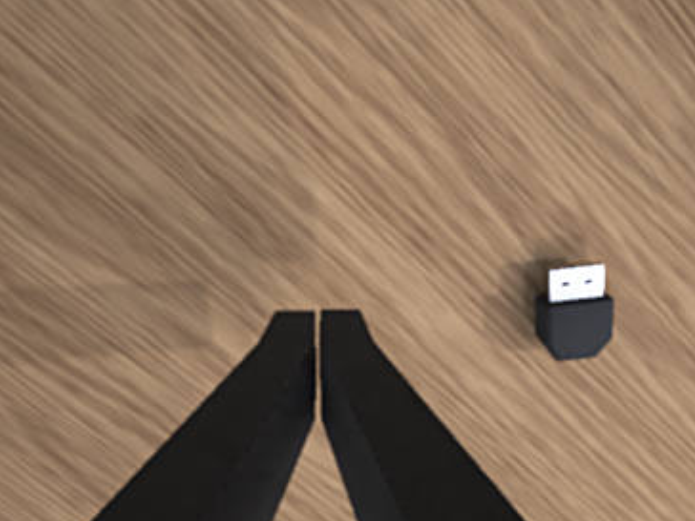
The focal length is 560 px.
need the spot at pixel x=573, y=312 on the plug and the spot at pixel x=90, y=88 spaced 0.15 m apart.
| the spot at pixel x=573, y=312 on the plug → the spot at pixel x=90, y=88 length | 0.138 m. |
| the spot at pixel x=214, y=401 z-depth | 0.093 m. |
